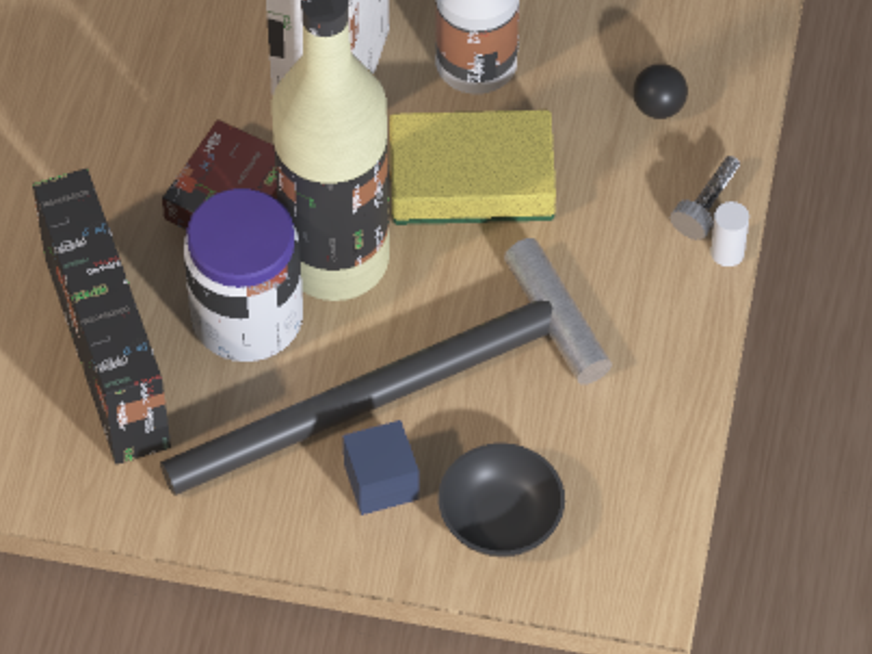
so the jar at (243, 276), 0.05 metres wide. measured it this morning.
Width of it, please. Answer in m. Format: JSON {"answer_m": 0.05}
